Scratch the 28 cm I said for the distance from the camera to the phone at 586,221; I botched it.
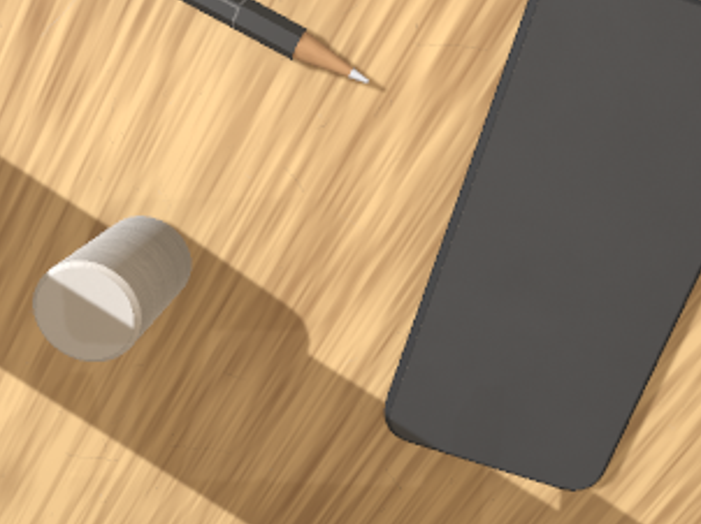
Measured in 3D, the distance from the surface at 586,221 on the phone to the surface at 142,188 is 12.7 cm.
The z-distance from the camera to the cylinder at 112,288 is 18.6 cm.
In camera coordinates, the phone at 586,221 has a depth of 19.9 cm.
